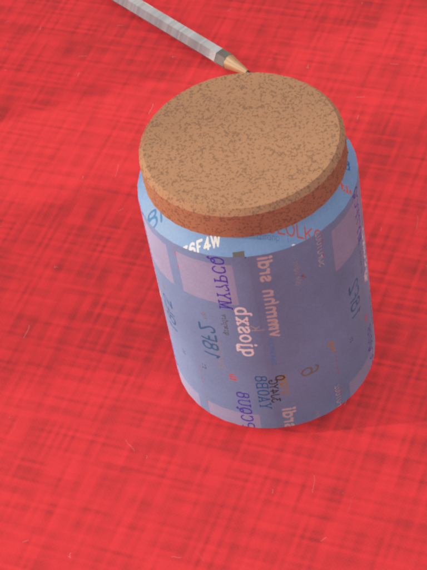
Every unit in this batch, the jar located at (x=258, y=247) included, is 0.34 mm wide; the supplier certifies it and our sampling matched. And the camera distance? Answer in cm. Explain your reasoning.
0.34 mm can't be right, so I'll go by the picture.
Physical size ≈ 8.5 cm
Edge pixels: (152, 260), (365, 239)
Size in pixels = √((365 − 152)² + (260 − 239)²) = 214 px
Focal length ≈ 1730 px
Depth = focal length × physical size ÷ size in pixels = 1730 × 8.5 ÷ 214 = 68.7 cm
